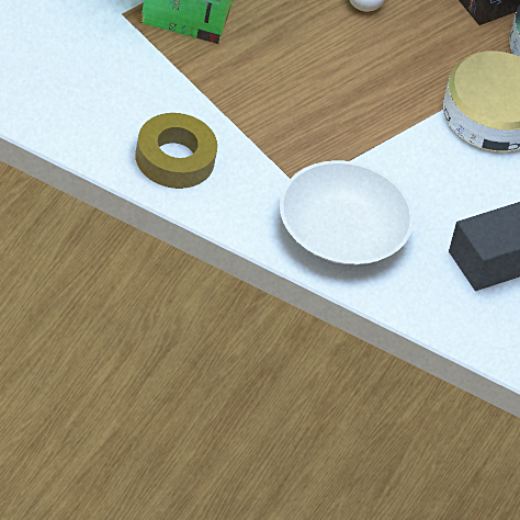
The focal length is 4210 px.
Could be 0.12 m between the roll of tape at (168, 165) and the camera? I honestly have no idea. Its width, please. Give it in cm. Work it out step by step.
Depth ~ 329.0 cm
Opposite edges: (138, 144), (215, 157)
Span in pixels = sqrt((215 - 138)**2 + (157 - 144)**2) = 78 px
Actual span = depth * span in pixels / focal length = 329.0 * 78 / 4210 = 6.1 cm
